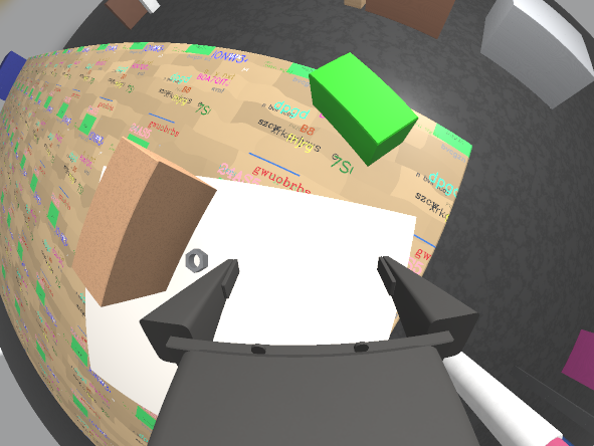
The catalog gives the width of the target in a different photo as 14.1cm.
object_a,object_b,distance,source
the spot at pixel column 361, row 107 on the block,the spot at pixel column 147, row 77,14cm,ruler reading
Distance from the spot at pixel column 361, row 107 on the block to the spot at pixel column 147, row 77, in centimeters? The answer is 14cm.
